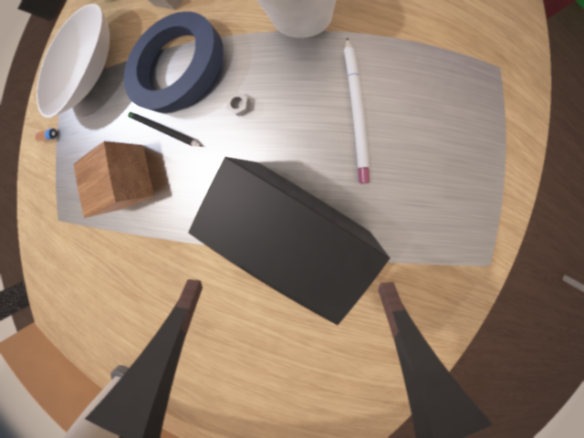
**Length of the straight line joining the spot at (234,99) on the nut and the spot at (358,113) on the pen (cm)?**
Around 11.2 cm.

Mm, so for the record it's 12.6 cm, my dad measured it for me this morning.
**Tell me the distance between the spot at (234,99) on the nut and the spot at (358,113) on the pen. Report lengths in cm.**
12.6 cm.

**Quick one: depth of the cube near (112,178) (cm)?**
Around 20.4 cm.

